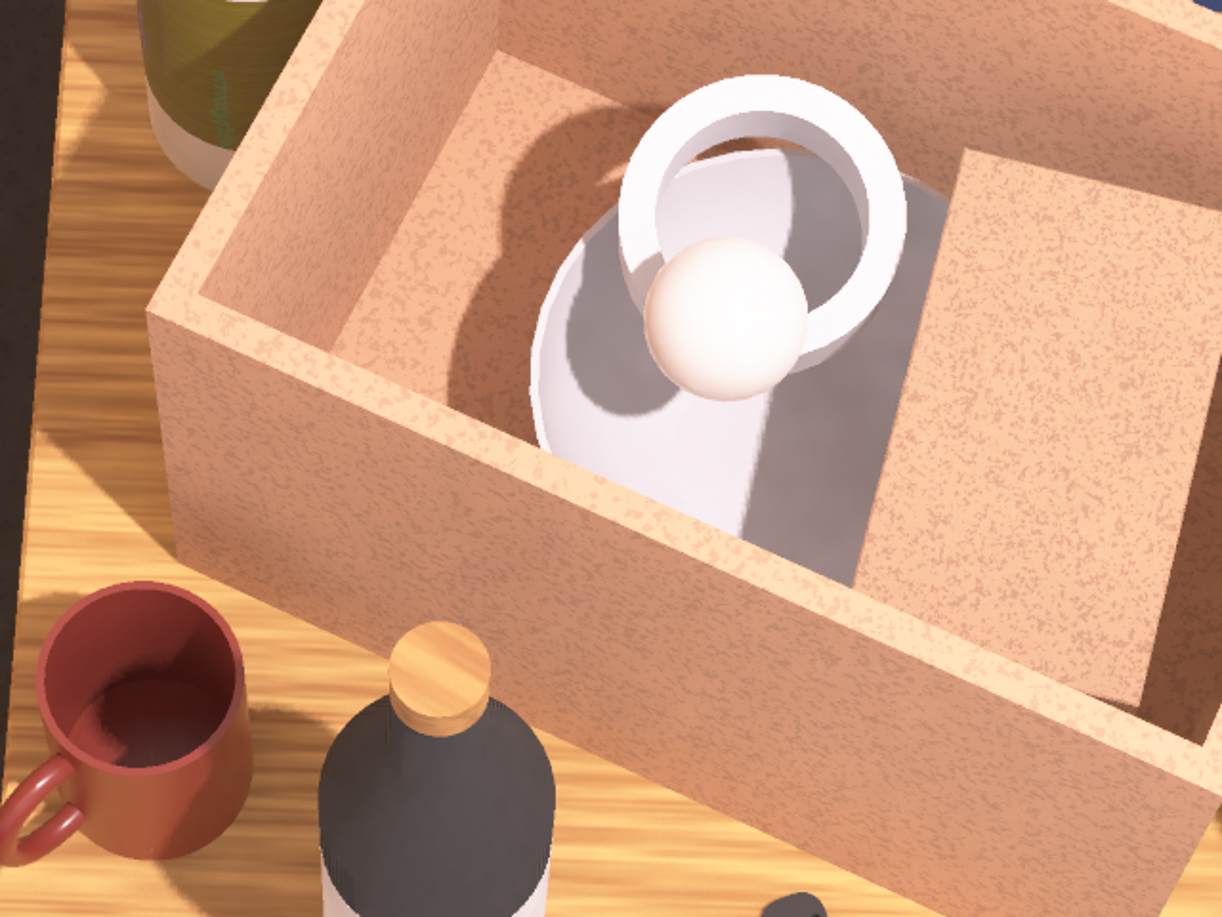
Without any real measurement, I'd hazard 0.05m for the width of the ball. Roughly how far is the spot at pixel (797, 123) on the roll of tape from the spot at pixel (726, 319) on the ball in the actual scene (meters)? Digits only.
0.11
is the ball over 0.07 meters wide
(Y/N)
N
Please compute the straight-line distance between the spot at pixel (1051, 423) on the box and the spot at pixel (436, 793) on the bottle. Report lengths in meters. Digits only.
0.27
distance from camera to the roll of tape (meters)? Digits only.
1.51
